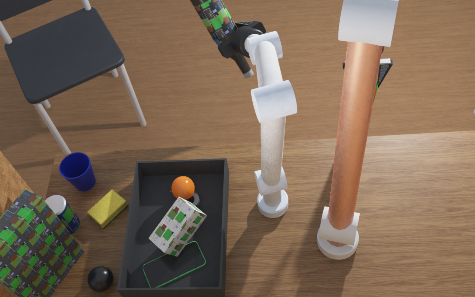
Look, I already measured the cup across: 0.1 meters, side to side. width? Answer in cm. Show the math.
Real span ≈ 10.0 cm (as stated)
Answer: 10.0 cm
